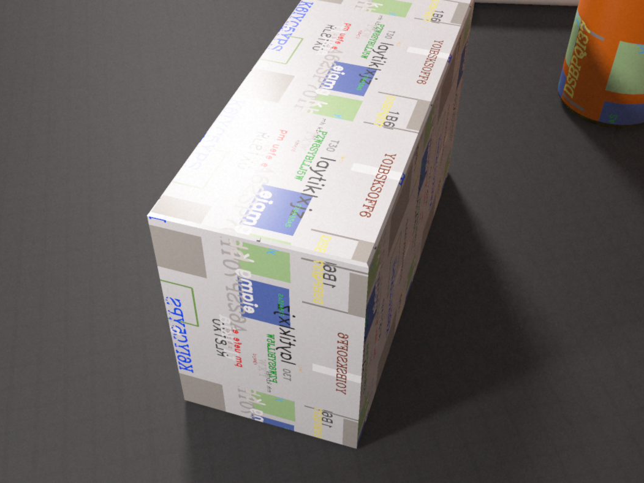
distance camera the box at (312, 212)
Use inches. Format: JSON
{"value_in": 8.6}
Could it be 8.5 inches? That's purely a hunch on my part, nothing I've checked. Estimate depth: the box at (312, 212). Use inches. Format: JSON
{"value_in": 8.6}
